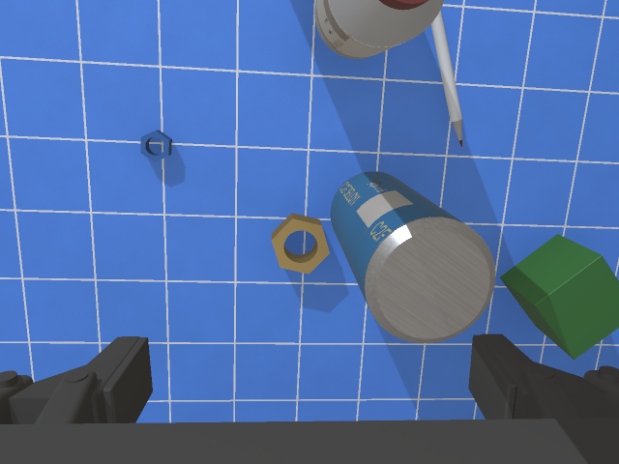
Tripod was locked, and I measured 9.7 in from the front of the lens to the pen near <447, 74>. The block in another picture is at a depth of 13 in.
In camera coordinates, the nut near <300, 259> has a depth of 10.4 in.
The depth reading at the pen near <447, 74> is 9.7 in.
